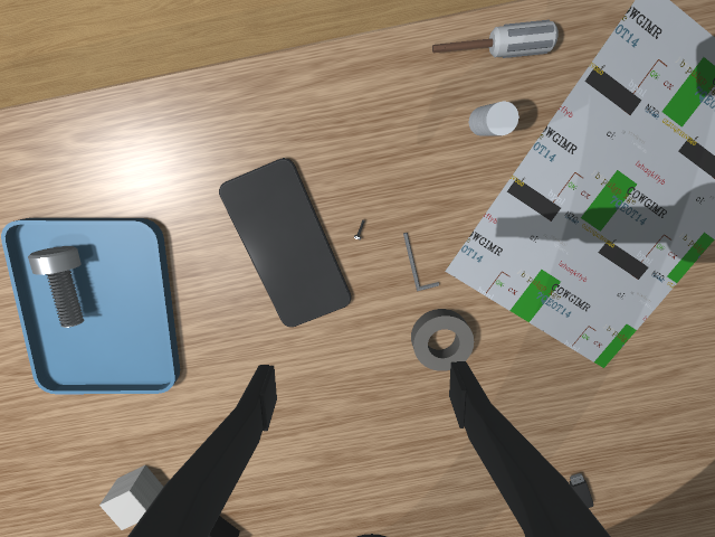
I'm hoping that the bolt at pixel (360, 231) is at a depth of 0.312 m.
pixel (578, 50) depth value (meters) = 0.381
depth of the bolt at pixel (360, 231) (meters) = 0.417
